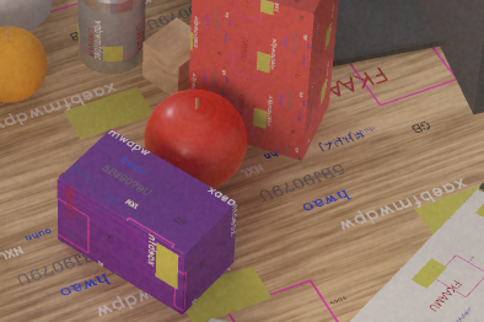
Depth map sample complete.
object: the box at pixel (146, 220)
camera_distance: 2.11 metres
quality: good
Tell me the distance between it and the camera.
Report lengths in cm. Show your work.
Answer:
Depth = 211.0 cm (your figure)
There's nothing to calculate: the depth is 211.0 cm.
